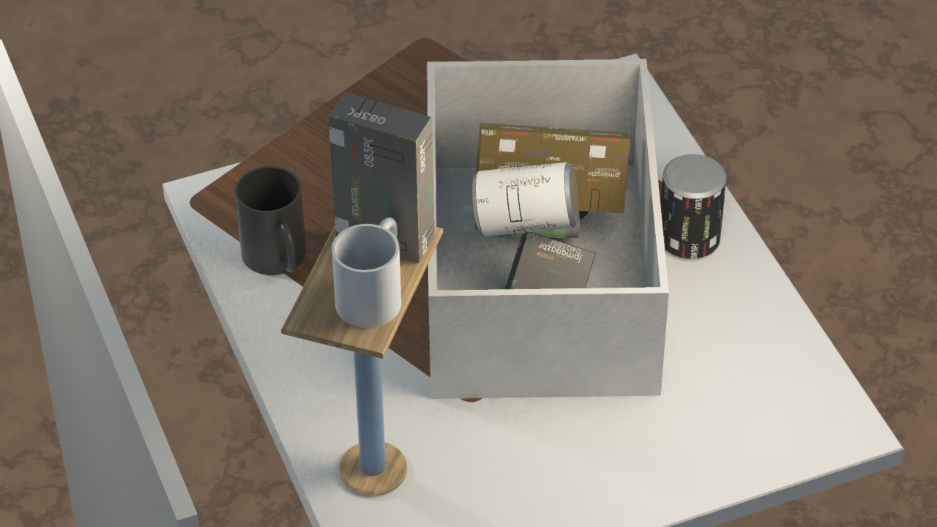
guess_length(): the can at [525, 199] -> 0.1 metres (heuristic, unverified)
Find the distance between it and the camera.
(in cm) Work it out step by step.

Real span ≈ 11.8 cm
Edge pixels: (473, 204), (578, 194)
Apparent span = √((578 − 473)² + (204 − 194)²) = 105 px
Focal length ≈ 2510 px
Distance from the camera = focal length × real span ÷ apparent span = 2510 × 11.8 ÷ 105 = 282.1 cm
